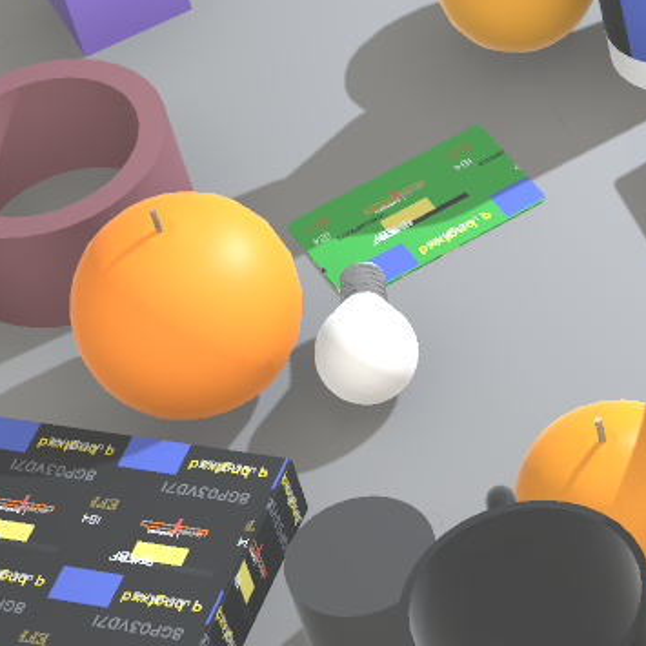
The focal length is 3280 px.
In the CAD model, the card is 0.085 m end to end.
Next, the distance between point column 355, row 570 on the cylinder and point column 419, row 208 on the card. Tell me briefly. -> Straight line: 0.215 m.
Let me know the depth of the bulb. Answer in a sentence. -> That's 1.15 m.
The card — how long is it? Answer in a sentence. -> The stated value is 0.085 m.
